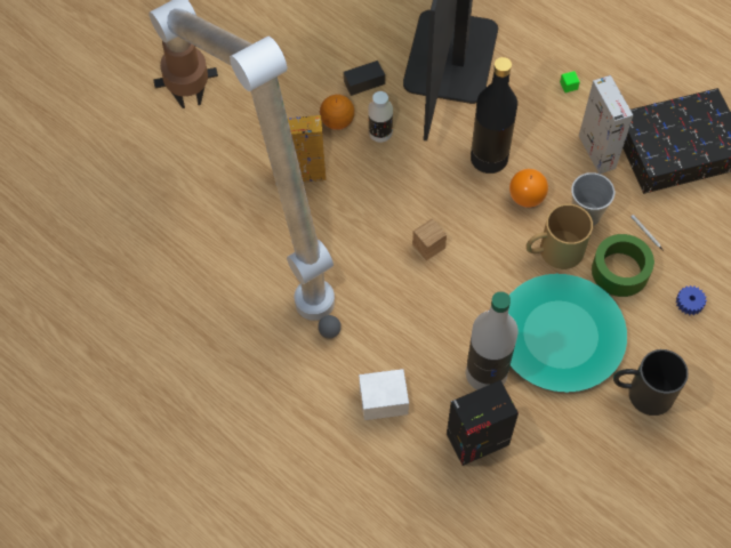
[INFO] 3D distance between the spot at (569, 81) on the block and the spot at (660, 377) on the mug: 0.65 metres
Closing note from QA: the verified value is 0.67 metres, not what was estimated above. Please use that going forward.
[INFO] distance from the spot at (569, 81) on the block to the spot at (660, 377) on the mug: 0.67 metres
